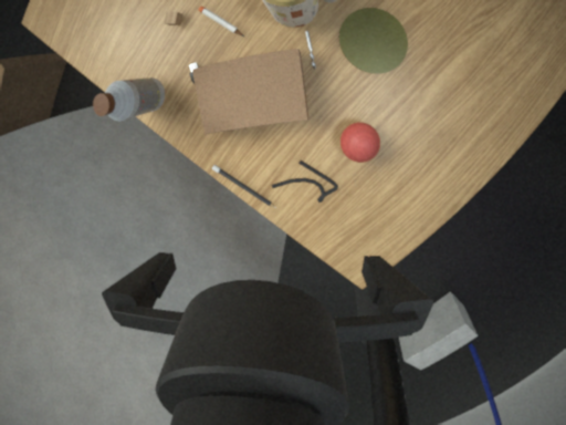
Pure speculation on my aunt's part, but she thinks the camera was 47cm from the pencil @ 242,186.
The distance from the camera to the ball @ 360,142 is 33cm.
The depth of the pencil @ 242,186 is 43cm.
